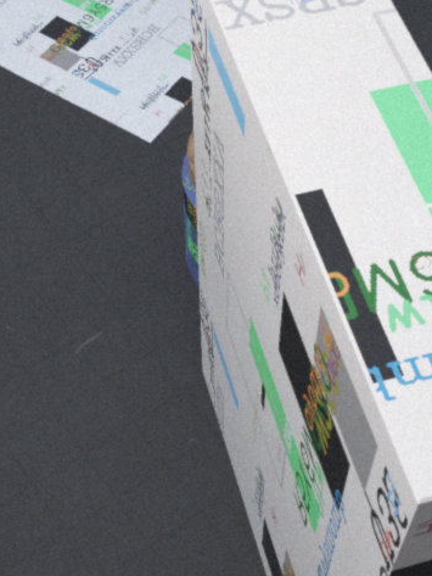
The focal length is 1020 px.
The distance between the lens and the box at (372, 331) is 25 centimeters.
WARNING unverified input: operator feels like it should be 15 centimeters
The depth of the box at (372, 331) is 25 centimeters.
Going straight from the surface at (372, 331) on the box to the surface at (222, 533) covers 29 centimeters.
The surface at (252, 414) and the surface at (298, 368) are 12 centimeters apart.
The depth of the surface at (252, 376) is 41 centimeters.
